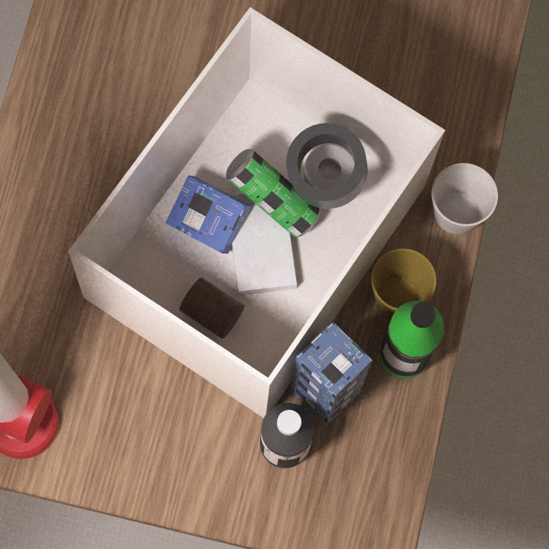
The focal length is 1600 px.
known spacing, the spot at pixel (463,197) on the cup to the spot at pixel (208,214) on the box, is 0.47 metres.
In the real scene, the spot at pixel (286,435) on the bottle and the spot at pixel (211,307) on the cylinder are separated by 0.3 metres, point to point.
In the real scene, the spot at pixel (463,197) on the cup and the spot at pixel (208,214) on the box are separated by 0.47 metres, point to point.
